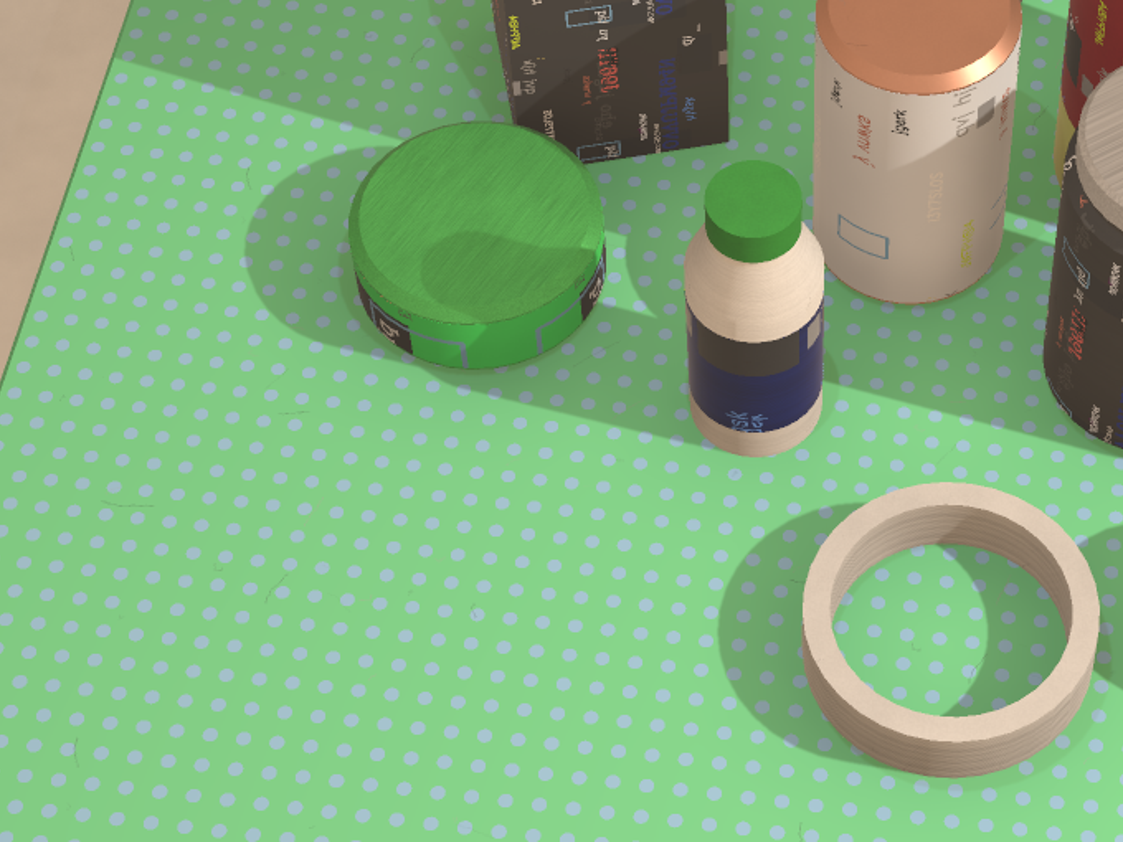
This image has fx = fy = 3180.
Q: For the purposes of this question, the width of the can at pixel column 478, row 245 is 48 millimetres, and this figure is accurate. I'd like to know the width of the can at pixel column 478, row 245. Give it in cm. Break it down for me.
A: True size = 4.8 cm (given)
There's nothing to calculate: the width is 4.8 cm.
